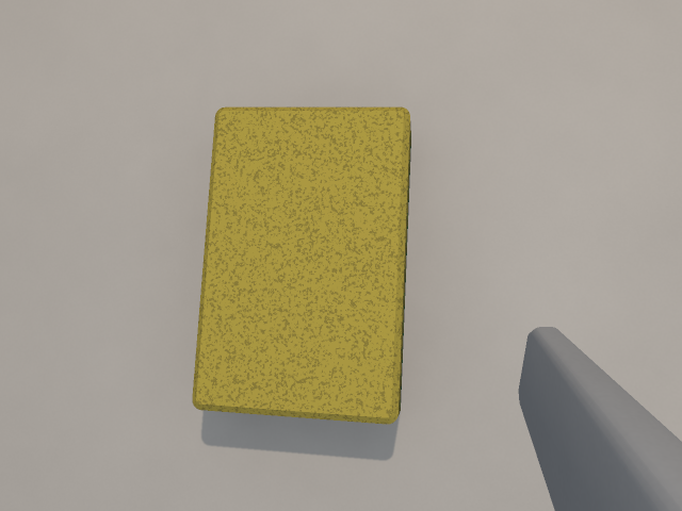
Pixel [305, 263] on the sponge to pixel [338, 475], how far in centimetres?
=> 7.2 cm
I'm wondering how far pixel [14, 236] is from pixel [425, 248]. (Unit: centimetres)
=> 15.3 cm
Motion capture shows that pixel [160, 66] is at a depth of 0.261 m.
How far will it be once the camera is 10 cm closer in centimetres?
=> 16.1 cm
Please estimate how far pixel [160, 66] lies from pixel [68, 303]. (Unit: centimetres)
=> 9.5 cm
